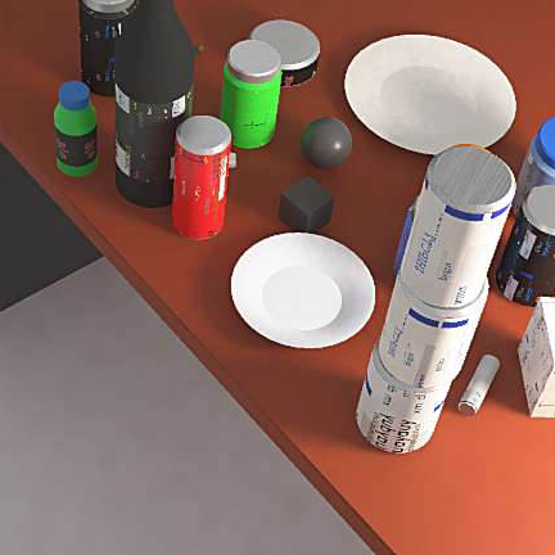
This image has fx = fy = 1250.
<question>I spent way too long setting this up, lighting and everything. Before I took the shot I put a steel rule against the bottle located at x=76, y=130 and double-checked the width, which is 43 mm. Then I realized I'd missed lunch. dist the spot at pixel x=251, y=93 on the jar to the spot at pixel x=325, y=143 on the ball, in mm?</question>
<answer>102</answer>
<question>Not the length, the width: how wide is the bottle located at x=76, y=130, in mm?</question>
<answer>43</answer>
